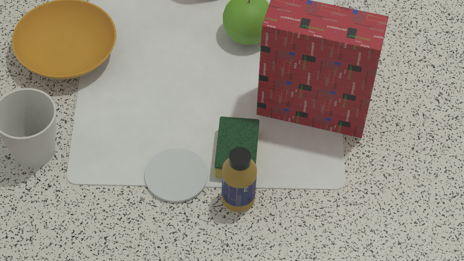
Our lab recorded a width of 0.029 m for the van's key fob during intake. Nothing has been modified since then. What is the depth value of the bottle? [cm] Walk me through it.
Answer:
Real size: about 4.6 cm
Opposite edges: (221, 179), (256, 179)
Size in pixels = 256 - 221 = 35 px
Focal length: about 960 px
Depth = focal length * real size / size in pixels = 960 * 4.6 / 35 = 126.2 cm
